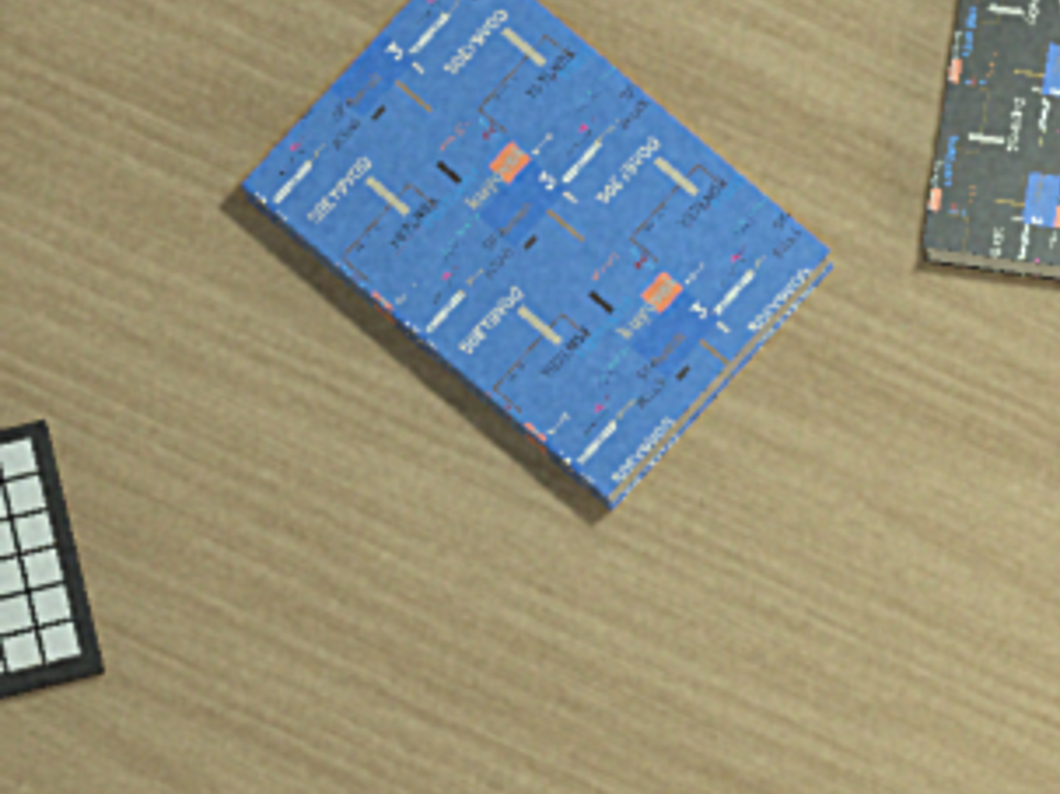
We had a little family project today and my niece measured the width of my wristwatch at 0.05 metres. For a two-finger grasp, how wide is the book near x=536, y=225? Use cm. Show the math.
Depth ≈ 539.3 cm
Endpoints: (427, 354), (647, 96)
Size in pixels = √((647 − 427)² + (354 − 96)²) = 339 px
Focal length ≈ 10980 px
True size = depth × size in pixels ÷ focal length = 539.3 × 339 ÷ 10980 = 16.7 cm
